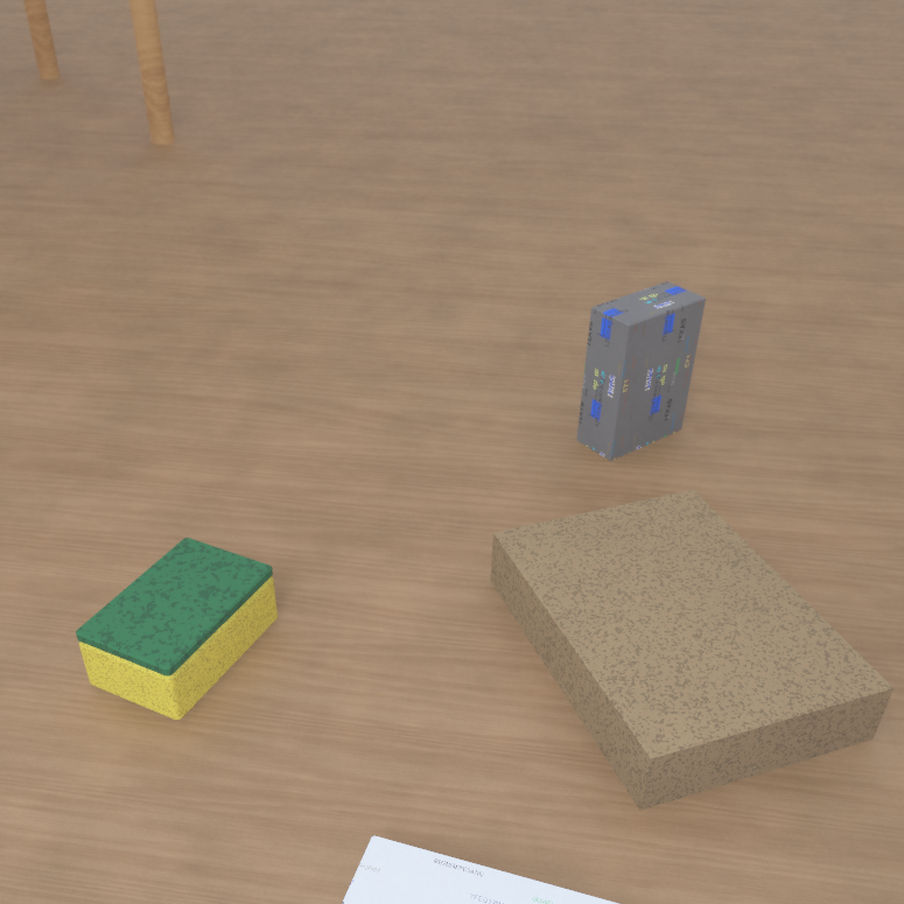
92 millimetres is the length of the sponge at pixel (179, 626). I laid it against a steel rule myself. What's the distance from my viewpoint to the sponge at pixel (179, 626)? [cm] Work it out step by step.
Physical span: about 9.2 cm, as given
Opposite edges: (112, 692), (241, 556)
Apparent span = sqrt((241 - 112)^2 + (692 - 556)^2) = 187 px
Focal length: about 1020 px
Distance from the camera = focal length * physical span / apparent span = 1020 * 9.2 / 187 = 50.2 cm
